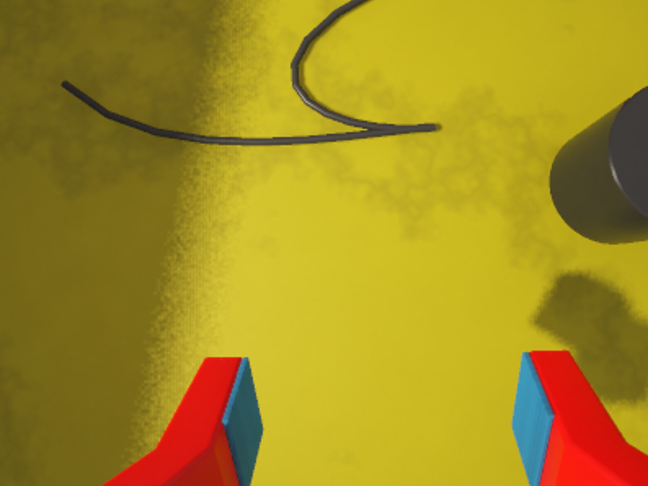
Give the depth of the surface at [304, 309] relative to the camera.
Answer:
Somewhere near 22.9 centimeters.
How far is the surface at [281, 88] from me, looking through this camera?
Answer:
The depth is 23.9 centimeters.
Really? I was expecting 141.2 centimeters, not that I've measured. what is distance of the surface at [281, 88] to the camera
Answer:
I'd estimate 23.9 centimeters.
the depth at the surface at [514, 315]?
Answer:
Estimated at 21.8 centimeters.
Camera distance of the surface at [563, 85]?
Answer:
I'd say 22.3 centimeters.
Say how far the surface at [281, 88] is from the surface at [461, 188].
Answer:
Looks like 10.5 centimeters.
